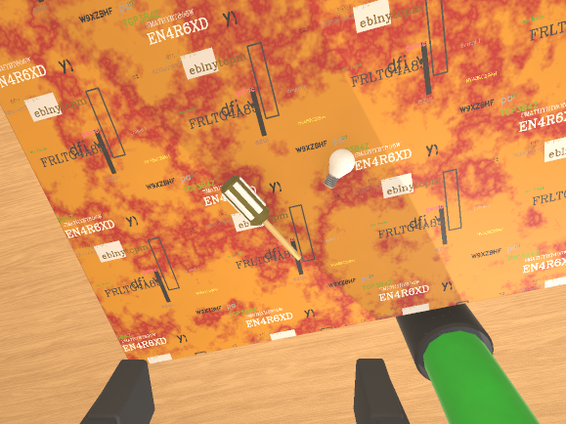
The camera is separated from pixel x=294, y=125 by 367 millimeters.
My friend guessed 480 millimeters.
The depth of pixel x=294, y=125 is 367 millimeters.
